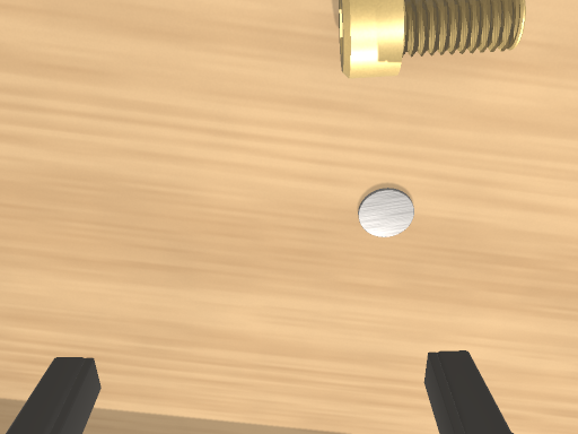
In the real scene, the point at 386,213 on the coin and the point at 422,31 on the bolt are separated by 8.1cm, point to point.
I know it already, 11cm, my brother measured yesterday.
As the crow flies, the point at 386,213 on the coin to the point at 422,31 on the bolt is 11cm.
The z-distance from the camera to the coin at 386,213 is 30.6cm.
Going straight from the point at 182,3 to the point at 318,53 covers 6.8cm.
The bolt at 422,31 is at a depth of 22.6cm.
